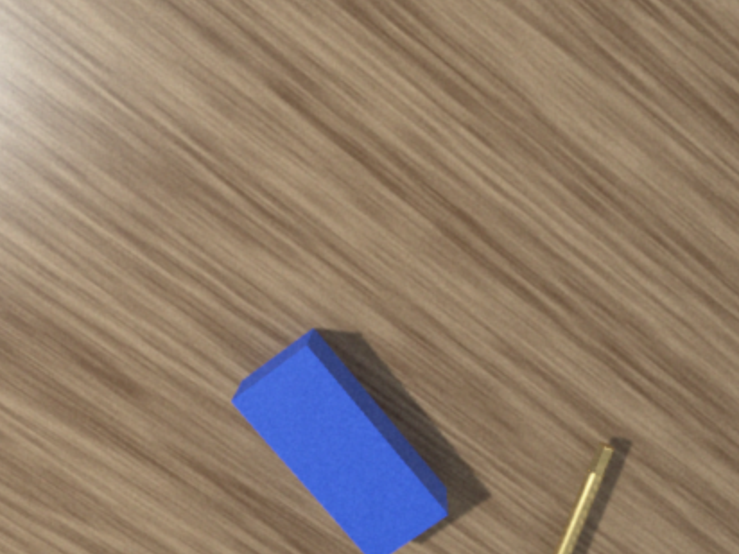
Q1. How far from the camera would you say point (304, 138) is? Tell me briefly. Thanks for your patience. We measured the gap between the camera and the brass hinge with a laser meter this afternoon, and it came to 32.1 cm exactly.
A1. I'd estimate 28.5 cm.

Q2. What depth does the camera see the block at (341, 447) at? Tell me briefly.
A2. It's 28.9 cm away.

